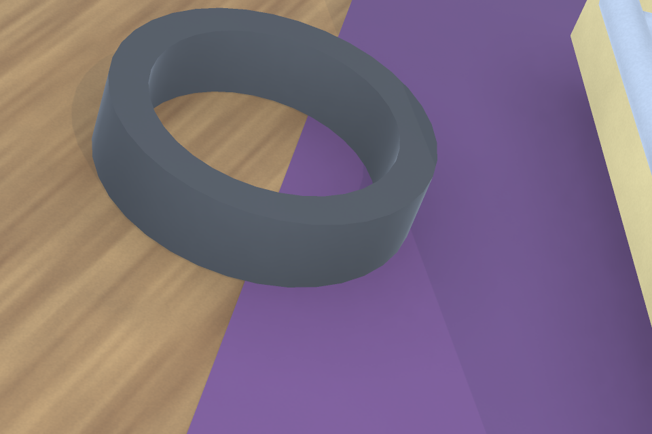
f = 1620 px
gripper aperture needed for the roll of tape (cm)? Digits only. 9.6
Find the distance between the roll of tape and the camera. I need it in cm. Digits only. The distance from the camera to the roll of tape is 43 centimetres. 43
